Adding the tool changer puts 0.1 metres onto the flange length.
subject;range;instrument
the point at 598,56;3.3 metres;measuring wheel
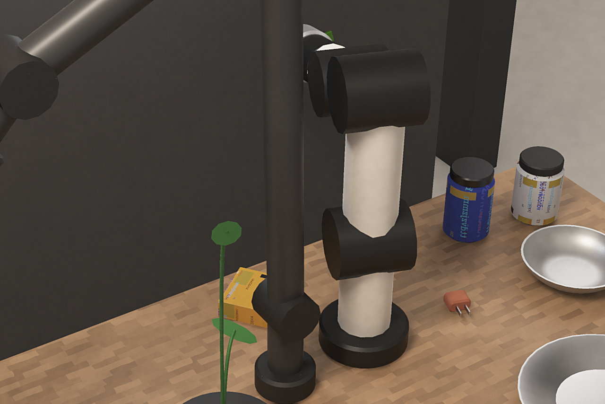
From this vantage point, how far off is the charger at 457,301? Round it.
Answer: That's 1.4 metres.
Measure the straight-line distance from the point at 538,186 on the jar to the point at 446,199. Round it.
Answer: Straight line: 0.1 metres.
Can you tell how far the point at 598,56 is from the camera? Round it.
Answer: The answer is 3.3 metres.
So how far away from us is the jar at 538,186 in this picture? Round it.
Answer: It's 1.5 metres away.
